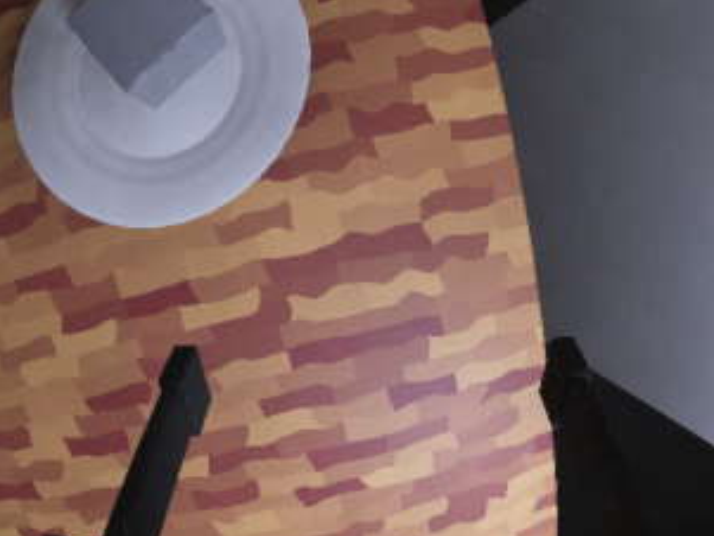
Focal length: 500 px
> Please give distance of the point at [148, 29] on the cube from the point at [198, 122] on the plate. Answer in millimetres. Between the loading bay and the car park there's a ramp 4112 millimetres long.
63 millimetres
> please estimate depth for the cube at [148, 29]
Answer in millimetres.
175 millimetres
